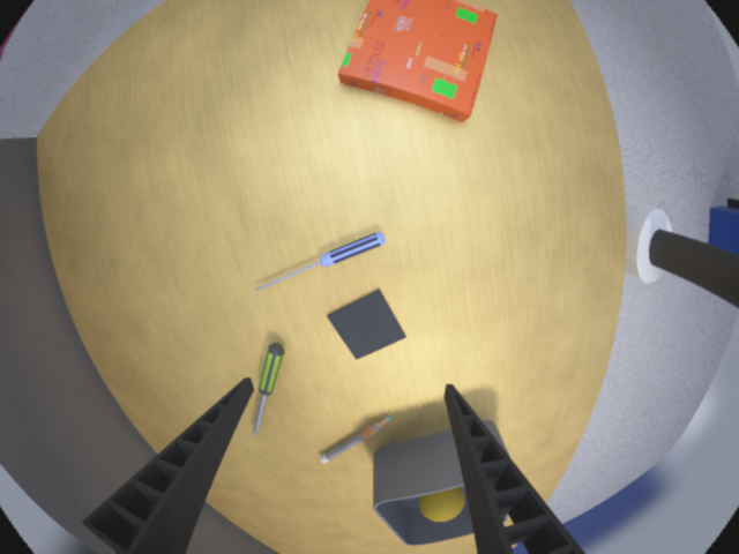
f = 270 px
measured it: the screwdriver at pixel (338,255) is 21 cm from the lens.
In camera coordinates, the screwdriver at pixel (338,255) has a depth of 21 cm.
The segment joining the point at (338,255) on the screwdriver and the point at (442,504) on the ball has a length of 35 cm.
